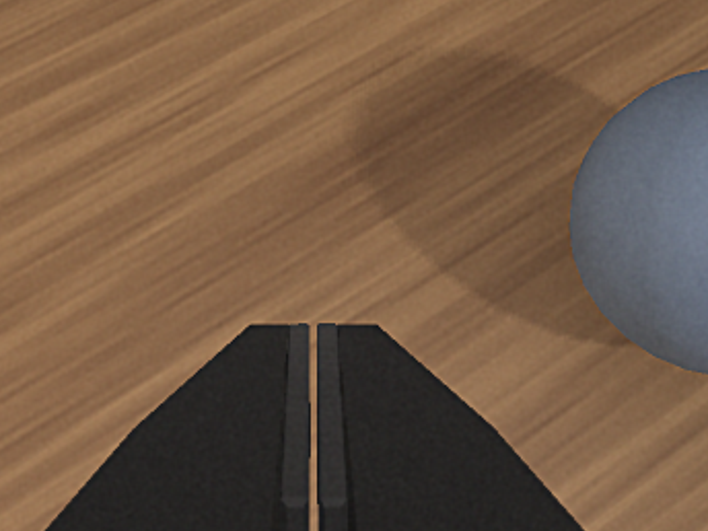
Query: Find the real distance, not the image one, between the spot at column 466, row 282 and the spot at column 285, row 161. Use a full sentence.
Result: Taking depth into account, the spot at column 466, row 282 and the spot at column 285, row 161 are 1.9 inches apart.
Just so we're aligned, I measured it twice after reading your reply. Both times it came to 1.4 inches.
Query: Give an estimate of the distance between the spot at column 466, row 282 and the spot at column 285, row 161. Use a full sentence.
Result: The Euclidean distance from the spot at column 466, row 282 to the spot at column 285, row 161 measures 1.4 inches.
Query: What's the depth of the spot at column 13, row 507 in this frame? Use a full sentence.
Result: The distance between the lens and the spot at column 13, row 507 is 5.6 inches.
